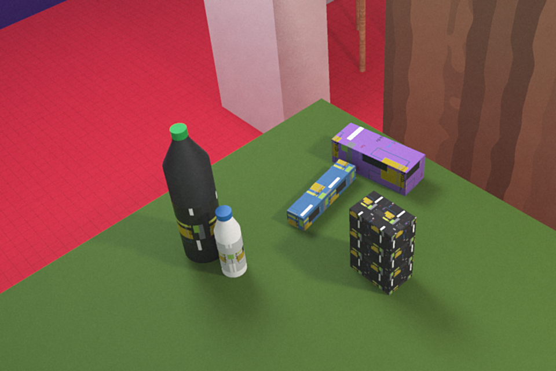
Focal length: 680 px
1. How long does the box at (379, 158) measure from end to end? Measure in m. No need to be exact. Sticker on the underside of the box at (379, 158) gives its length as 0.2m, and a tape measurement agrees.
0.2m
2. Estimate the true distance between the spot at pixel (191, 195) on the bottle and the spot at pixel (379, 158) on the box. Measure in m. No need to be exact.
0.4m
